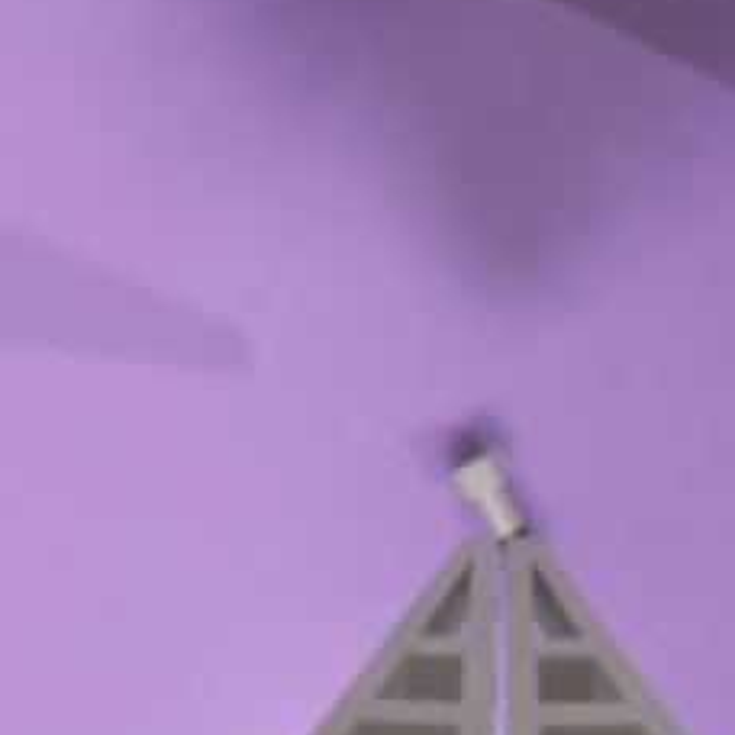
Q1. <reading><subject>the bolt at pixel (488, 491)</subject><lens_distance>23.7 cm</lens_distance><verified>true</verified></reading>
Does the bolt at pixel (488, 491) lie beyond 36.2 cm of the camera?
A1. No

